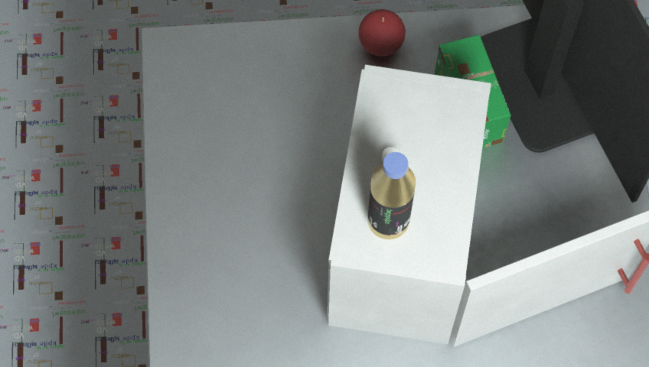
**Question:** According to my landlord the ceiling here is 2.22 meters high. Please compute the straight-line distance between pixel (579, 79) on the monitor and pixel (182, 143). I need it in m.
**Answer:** about 0.61 meters

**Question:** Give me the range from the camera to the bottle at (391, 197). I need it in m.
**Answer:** about 1.73 meters

